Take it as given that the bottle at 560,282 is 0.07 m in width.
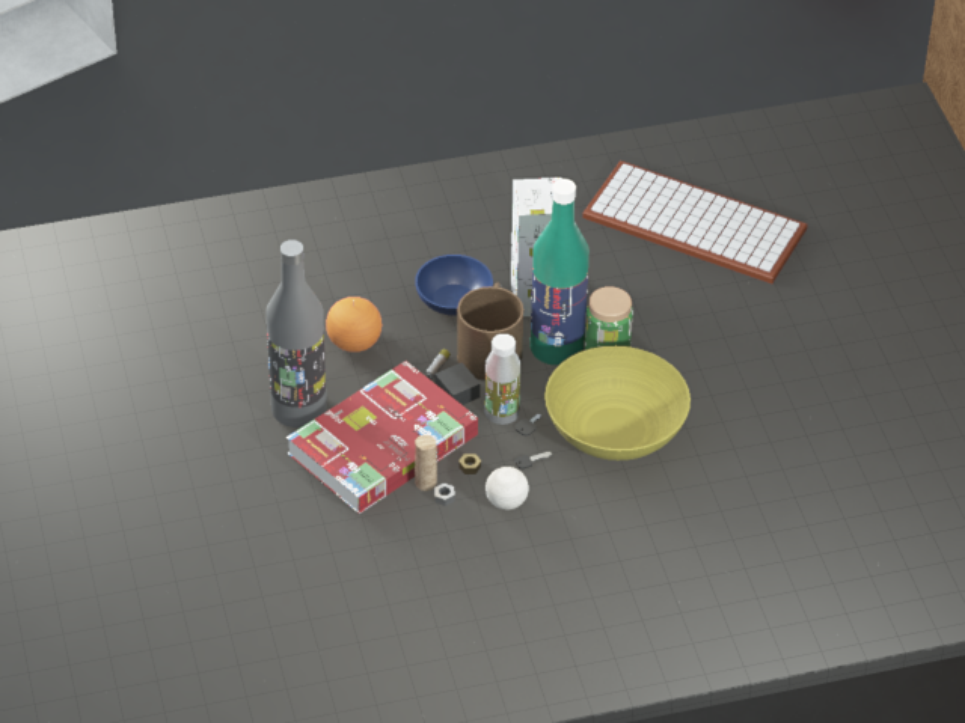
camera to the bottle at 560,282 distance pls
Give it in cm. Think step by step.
Physical span = 7.0 cm (your figure)
Endpoints: (532, 271), (586, 273)
Span in the image = sqrt((586 - 532)^2 + (273 - 271)^2) = 54 px
Focal length: about 2970 px
Depth = focal length * physical span / span in the image = 2970 * 7.0 / 54 = 385.0 cm
